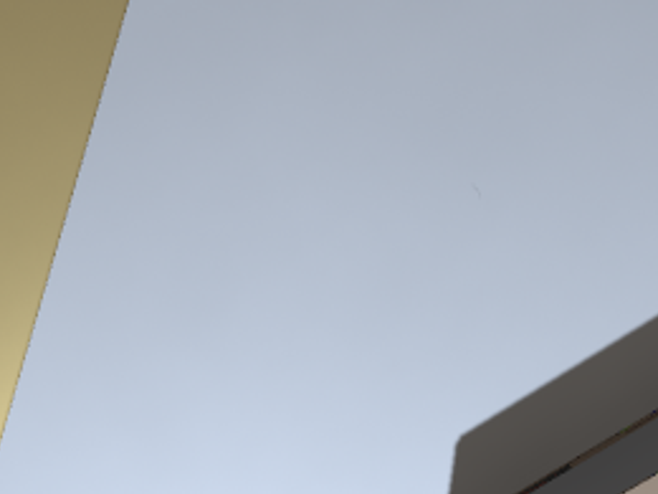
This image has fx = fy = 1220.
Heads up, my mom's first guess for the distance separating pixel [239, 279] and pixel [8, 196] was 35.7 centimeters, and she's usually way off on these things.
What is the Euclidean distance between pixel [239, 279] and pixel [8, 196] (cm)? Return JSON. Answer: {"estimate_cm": 6.7}
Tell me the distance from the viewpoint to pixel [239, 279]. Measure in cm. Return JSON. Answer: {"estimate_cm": 33.3}
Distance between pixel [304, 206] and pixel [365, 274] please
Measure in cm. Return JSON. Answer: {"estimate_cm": 2.7}
